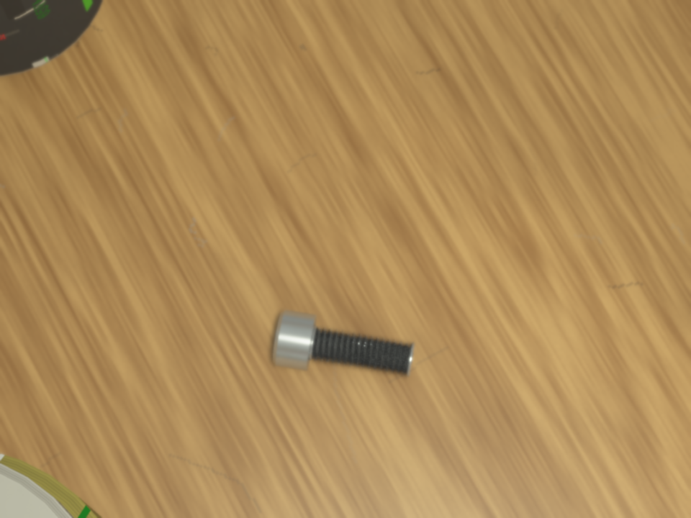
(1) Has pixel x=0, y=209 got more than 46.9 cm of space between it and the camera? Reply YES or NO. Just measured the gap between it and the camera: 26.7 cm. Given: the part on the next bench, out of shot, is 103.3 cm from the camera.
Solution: NO
